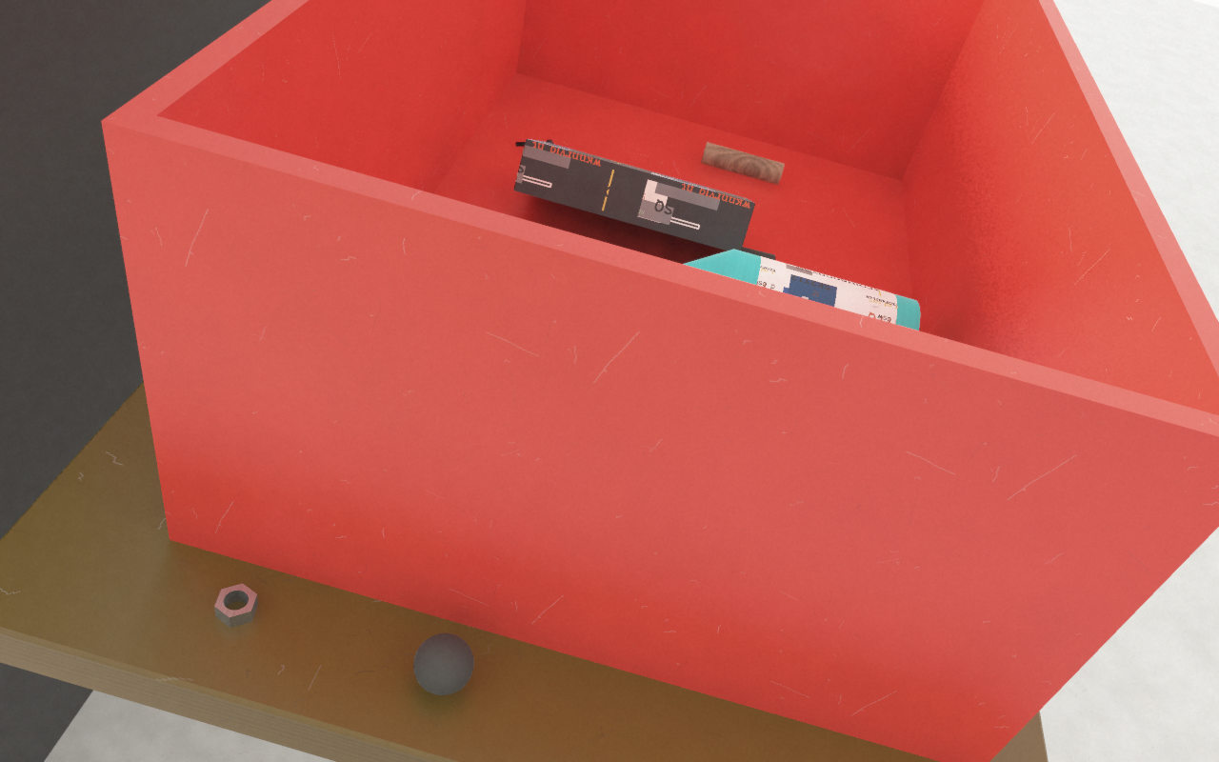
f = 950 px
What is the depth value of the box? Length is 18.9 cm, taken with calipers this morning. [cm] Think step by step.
Real size = 18.9 cm, as given
Edges: (520, 163), (747, 227)
Apparent size = sqrt((747 - 520)^2 + (227 - 163)^2) = 236 px
Depth = focal length * real size / apparent size = 950 * 18.9 / 236 = 76.1 cm
